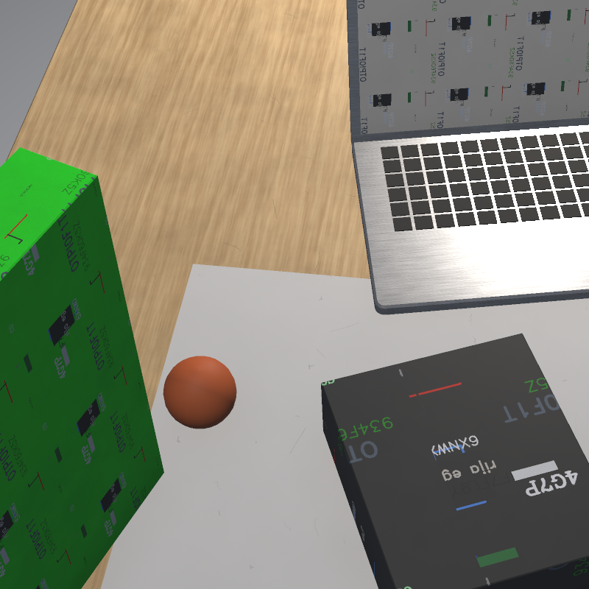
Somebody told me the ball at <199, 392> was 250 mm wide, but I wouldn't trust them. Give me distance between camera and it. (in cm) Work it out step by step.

Actual size: about 5.5 cm
Endpoints: (163, 392), (235, 392)
Size in the image = 235 - 163 = 72 px
Focal length: about 1240 px
Distance from the camera = focal length * actual size / size in the image = 1240 * 5.5 / 72 = 94.7 cm
